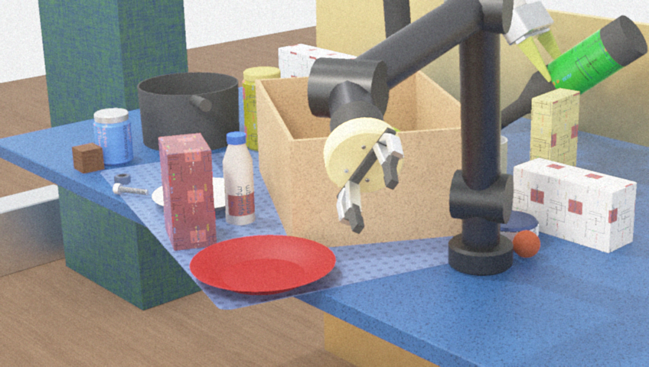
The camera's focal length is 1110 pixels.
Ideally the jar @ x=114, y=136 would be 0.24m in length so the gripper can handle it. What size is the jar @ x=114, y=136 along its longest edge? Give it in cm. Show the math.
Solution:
Distance ~ 206.5 cm
Edges: (110, 108), (115, 165)
Span in the image = sqrt((115 - 110)**2 + (165 - 108)**2) = 57 px
True span = distance * span in the image / focal length = 206.5 * 57 / 1110 = 10.6 cm
